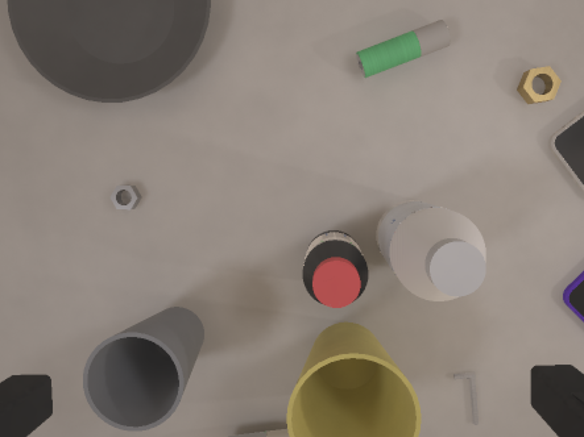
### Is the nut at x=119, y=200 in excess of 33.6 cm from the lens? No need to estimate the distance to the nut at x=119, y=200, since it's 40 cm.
yes

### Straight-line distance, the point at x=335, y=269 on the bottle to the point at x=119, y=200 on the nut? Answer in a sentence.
The straight-line distance between the point at x=335, y=269 on the bottle and the point at x=119, y=200 on the nut is 19.6 cm.

